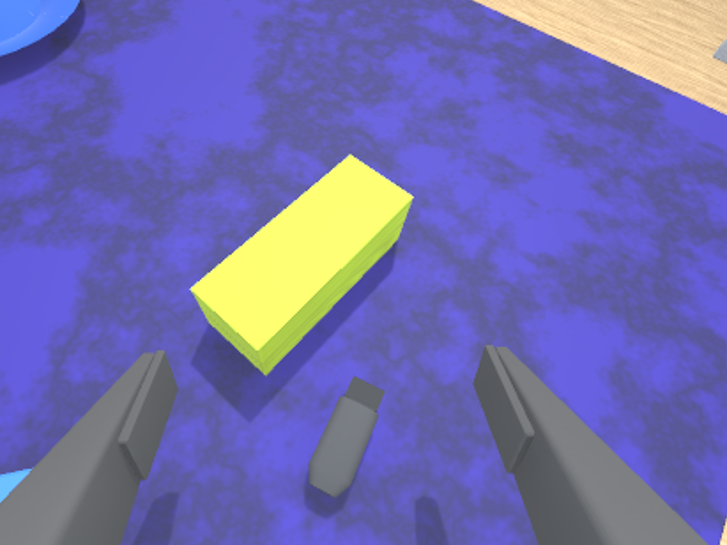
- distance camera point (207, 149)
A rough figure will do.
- 24 cm.
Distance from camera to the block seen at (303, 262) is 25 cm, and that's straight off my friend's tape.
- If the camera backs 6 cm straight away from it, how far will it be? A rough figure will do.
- 31 cm.
